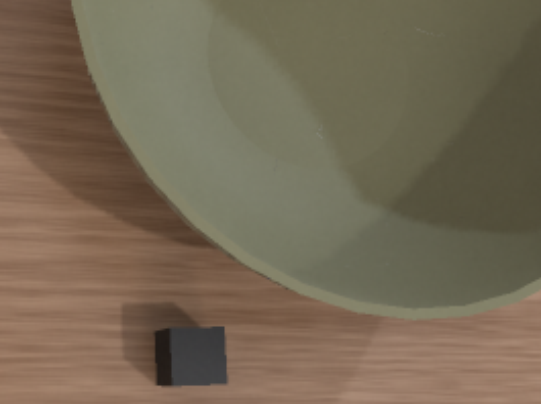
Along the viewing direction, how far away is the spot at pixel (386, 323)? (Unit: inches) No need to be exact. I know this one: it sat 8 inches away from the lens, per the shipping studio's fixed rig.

8 inches.

